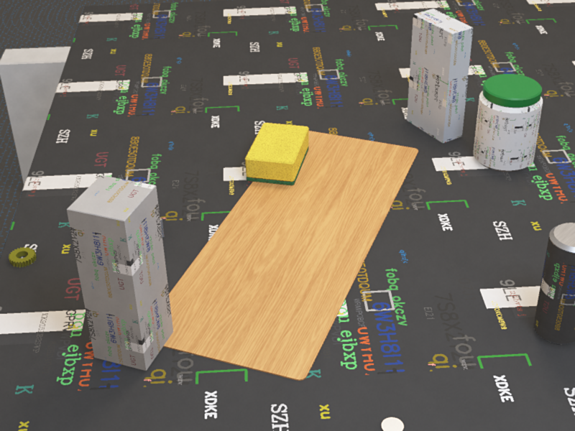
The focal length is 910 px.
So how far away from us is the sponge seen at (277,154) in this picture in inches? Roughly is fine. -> 51 inches
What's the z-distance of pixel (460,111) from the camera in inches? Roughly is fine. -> 54 inches
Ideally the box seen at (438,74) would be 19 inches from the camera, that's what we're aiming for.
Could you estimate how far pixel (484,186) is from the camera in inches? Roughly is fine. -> 51 inches
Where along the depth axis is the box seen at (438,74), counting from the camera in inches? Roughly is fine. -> 53 inches
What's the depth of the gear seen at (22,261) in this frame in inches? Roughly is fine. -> 45 inches
